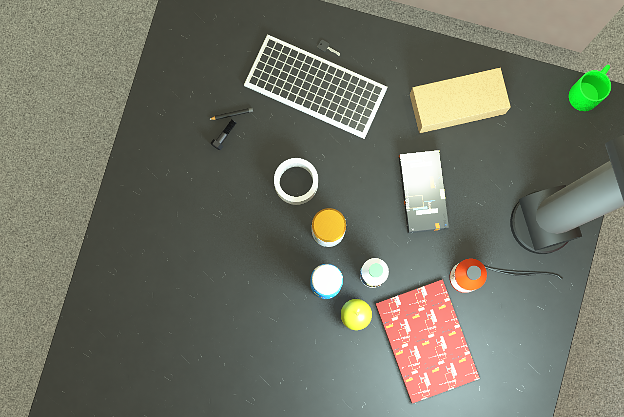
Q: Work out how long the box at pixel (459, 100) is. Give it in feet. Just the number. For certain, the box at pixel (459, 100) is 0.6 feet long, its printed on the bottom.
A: 0.6
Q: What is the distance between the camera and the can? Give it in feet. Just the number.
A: 6.8
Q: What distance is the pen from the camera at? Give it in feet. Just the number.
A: 7.2
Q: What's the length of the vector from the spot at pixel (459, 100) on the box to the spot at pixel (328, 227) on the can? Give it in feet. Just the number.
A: 1.2
